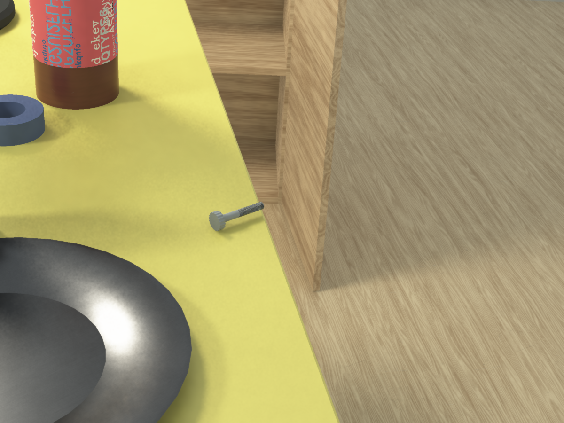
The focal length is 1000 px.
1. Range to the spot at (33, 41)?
88.2 cm.
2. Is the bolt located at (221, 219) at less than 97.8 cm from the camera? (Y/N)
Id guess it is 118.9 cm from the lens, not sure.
Y.
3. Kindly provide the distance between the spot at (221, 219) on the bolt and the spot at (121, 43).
38.2 cm.
